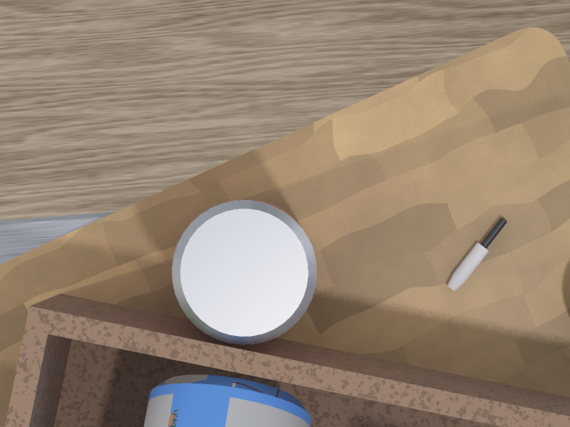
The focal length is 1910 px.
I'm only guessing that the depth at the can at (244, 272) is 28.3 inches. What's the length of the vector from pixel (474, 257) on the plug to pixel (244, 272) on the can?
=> 6.4 inches
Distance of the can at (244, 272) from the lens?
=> 34 inches
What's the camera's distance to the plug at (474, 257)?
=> 38.5 inches
